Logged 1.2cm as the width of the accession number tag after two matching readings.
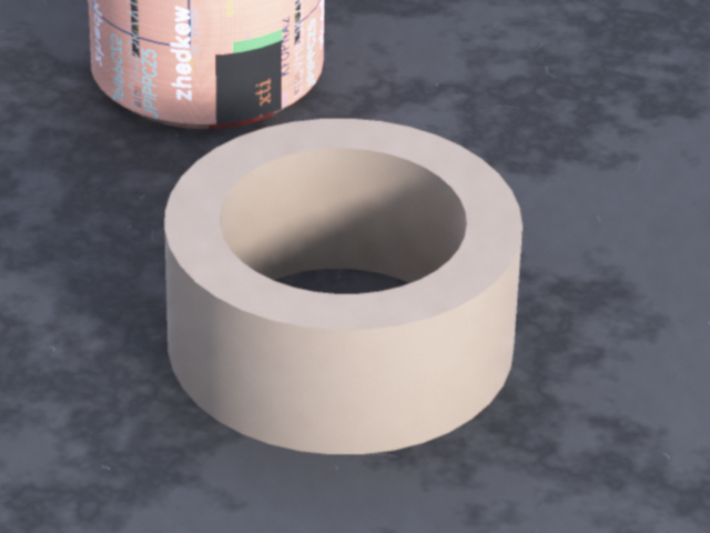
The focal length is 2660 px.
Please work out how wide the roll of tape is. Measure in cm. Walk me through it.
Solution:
Distance ≈ 81.0 cm
Edges: (166, 286), (517, 286)
Apparent span = 517 − 166 = 351 px
True span = distance × apparent span ÷ focal length = 81.0 × 351 ÷ 2660 = 10.7 cm
